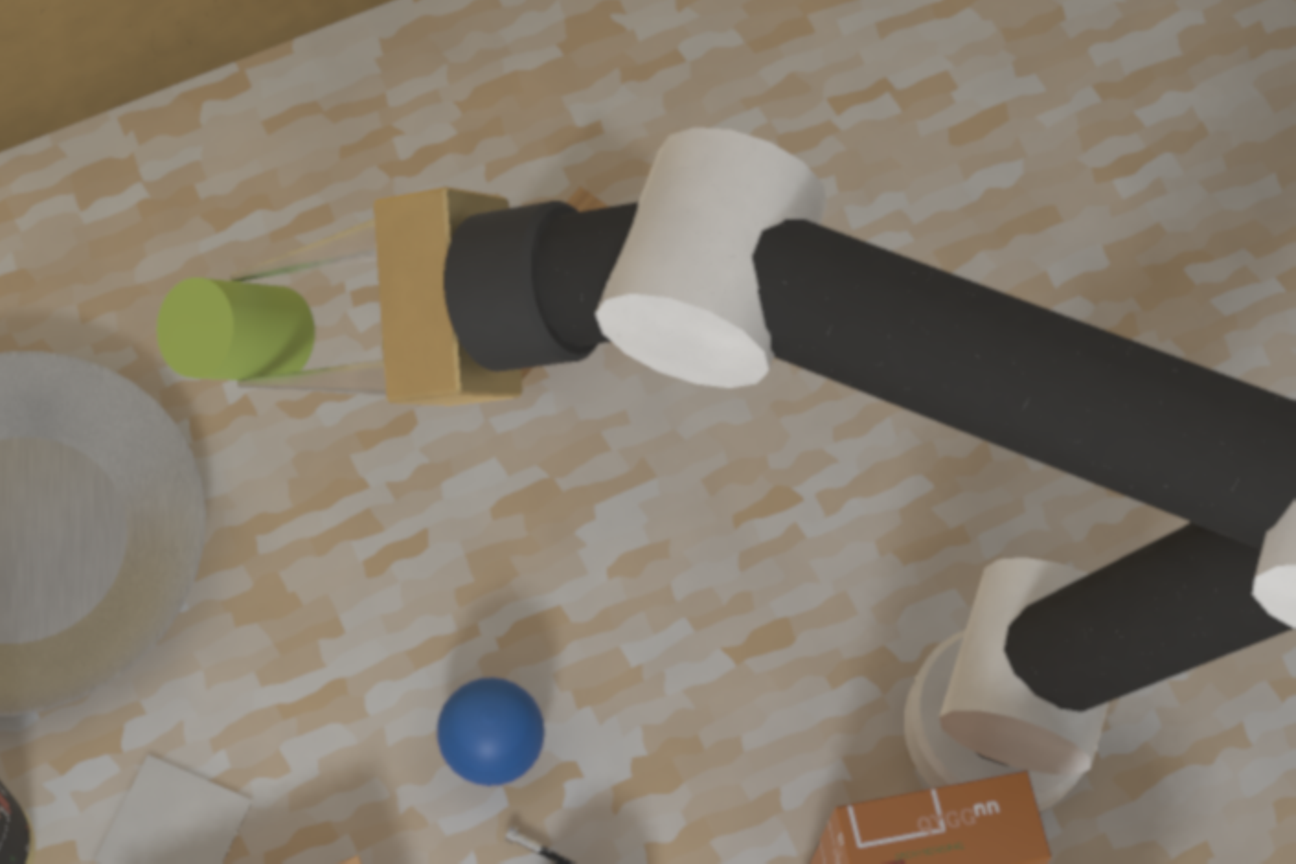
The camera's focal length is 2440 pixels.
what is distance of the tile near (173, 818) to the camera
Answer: 1.281 m
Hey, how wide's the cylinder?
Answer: 0.046 m
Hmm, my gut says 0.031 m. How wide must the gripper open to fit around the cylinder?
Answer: 0.046 m
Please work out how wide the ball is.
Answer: 0.055 m
